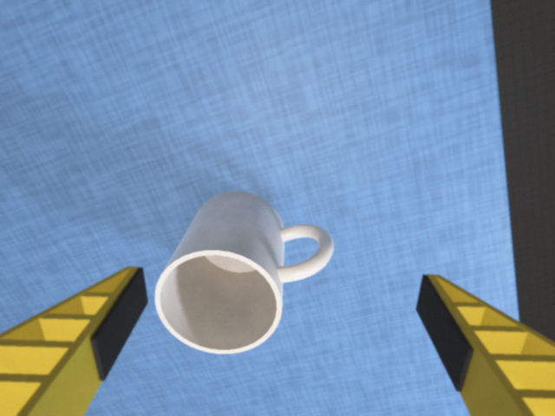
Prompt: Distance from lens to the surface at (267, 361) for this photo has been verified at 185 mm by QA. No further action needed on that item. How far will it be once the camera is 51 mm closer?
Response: 134 mm

